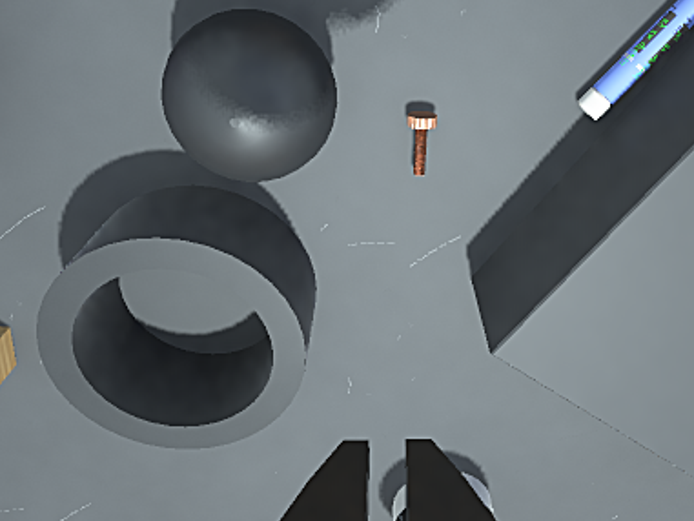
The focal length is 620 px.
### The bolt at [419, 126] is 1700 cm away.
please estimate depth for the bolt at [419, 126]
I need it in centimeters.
I think there's been a mix-up: it looks like 24.1 cm, not 1700 cm.

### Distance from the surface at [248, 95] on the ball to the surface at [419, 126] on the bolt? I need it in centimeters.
7.6 cm.

